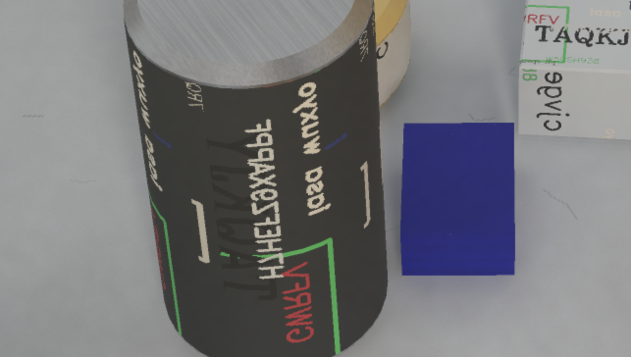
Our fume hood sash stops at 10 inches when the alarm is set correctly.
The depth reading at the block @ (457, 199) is 30.3 inches.
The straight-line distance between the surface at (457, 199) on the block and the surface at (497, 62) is 3.2 inches.
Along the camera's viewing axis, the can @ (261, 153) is 26.9 inches out.
